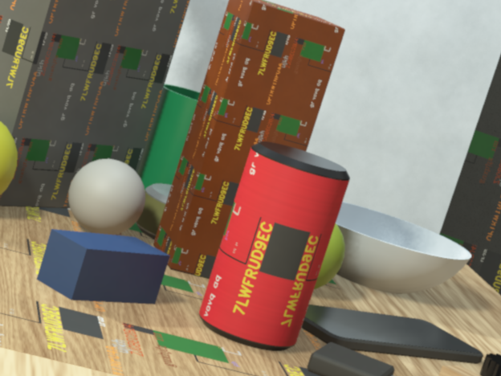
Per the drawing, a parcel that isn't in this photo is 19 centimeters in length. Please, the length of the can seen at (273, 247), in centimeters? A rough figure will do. 13
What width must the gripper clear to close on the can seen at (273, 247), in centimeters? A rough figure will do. 6
